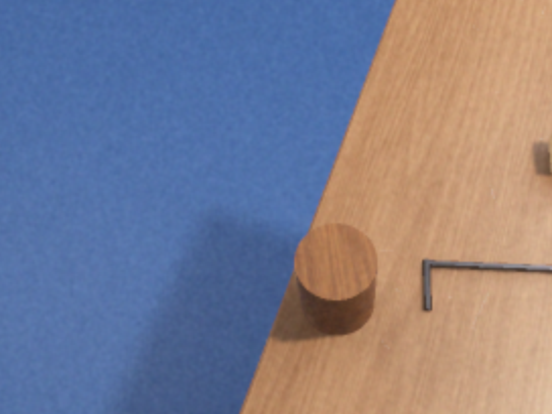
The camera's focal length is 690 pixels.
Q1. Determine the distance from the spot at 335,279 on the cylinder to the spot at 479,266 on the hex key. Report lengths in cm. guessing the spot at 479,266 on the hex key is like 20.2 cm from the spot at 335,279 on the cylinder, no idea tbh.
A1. 9.8 cm.

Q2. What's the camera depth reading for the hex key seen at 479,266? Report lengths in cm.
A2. 39.2 cm.

